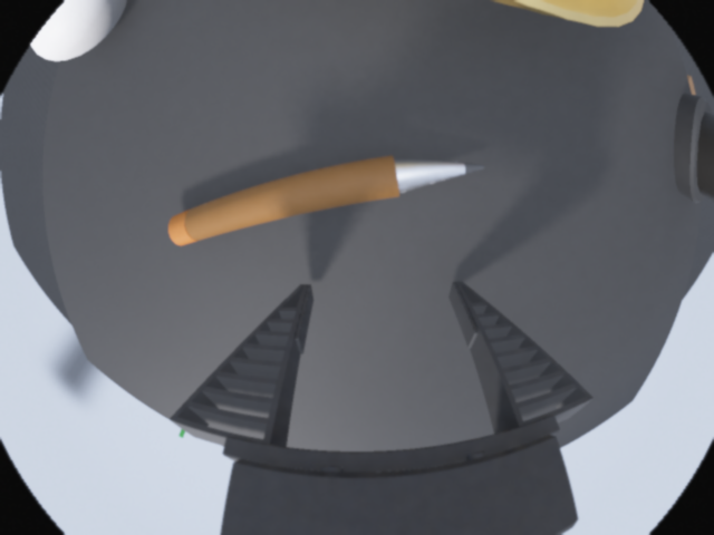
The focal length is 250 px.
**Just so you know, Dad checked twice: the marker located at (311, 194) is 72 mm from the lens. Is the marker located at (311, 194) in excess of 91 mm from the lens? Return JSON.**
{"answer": false}

